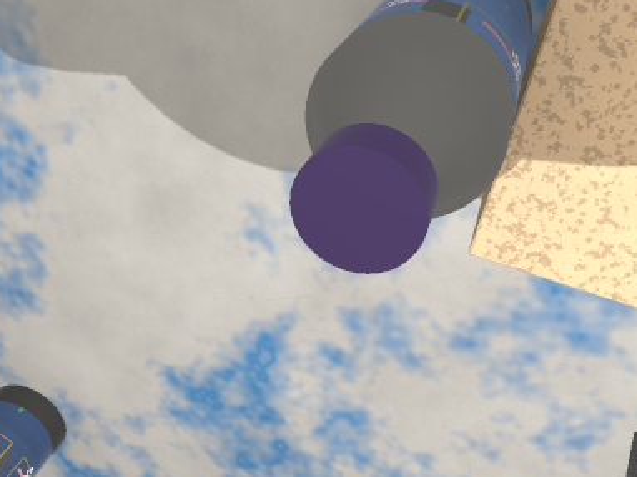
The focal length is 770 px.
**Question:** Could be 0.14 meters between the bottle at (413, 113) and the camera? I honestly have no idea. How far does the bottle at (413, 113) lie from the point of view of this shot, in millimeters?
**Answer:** 171

